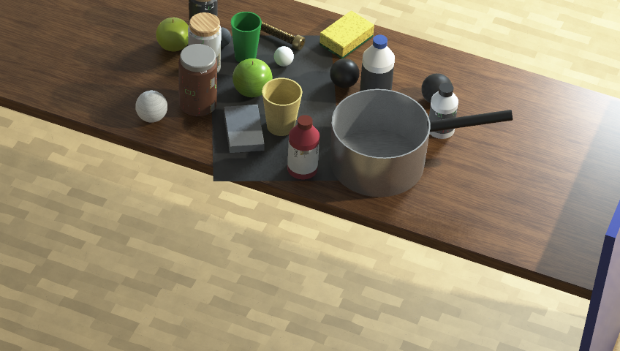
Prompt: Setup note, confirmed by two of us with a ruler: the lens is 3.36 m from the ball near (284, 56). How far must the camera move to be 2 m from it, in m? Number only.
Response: 1.36

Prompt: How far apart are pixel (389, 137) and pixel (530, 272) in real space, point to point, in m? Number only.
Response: 0.37

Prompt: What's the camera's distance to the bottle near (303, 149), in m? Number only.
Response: 3.14

